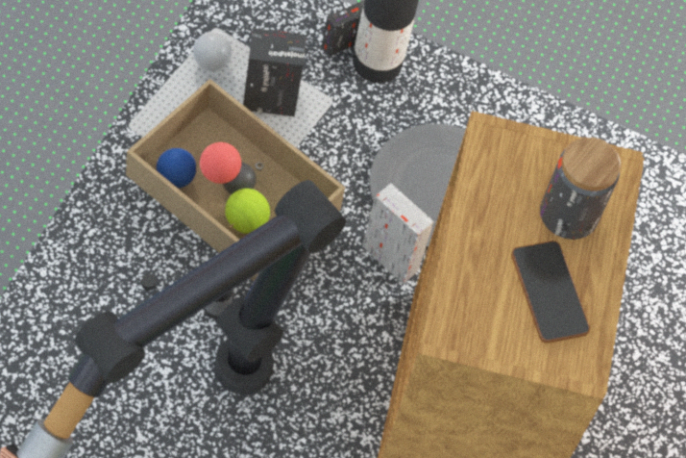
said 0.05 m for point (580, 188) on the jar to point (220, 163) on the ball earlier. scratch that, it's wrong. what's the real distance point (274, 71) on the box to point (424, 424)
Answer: 0.77 m
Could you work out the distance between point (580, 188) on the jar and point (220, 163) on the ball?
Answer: 0.79 m
